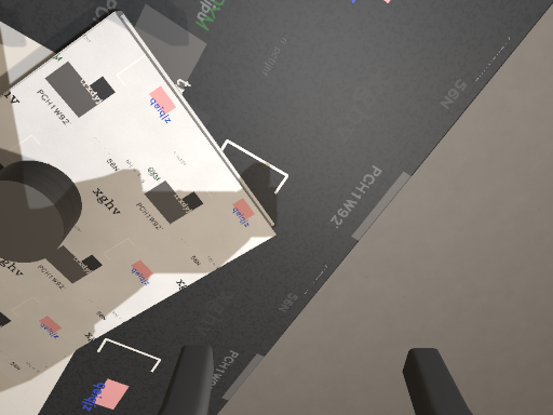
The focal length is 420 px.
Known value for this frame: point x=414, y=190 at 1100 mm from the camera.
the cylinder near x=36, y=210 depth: 215 mm
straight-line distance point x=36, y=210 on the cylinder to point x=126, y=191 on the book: 48 mm
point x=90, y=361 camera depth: 320 mm
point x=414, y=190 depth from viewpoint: 1100 mm
